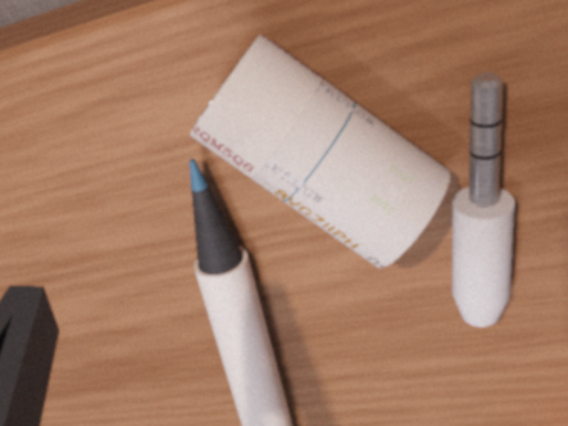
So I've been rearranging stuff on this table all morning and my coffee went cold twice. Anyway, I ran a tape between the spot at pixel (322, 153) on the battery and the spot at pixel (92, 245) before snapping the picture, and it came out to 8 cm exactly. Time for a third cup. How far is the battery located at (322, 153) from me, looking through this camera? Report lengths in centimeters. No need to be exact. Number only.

16

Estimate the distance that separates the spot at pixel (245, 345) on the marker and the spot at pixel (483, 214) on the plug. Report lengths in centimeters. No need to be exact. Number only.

7

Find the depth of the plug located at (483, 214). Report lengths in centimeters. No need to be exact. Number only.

17

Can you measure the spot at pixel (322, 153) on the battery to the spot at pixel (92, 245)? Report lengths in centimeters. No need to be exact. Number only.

8

